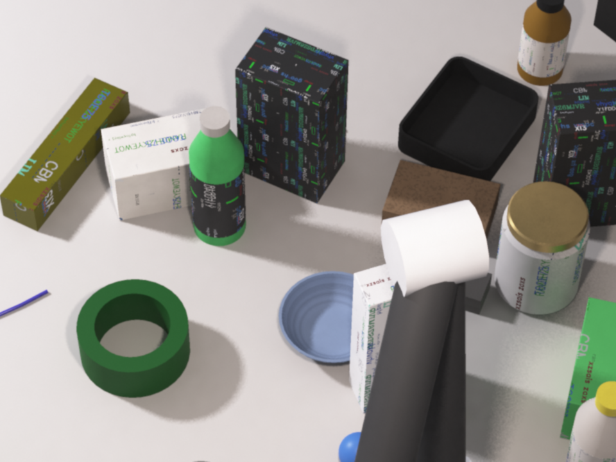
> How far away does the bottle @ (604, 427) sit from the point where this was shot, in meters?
1.83
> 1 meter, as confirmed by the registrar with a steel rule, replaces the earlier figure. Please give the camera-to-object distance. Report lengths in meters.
1
